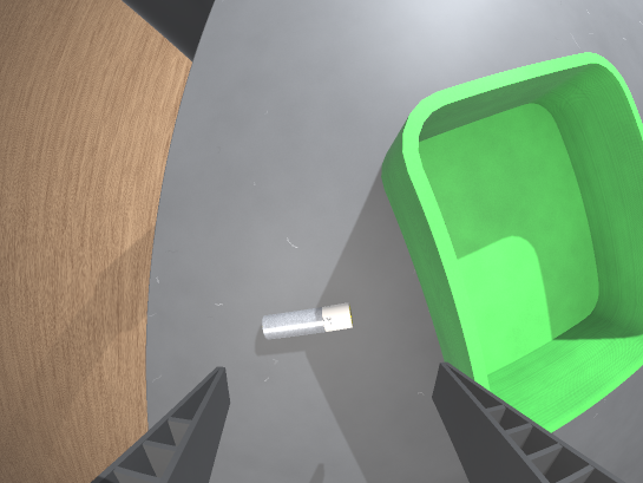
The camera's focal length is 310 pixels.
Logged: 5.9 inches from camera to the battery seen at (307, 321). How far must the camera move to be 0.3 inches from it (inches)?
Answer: 5.6 inches
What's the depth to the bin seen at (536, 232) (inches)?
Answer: 5.7 inches
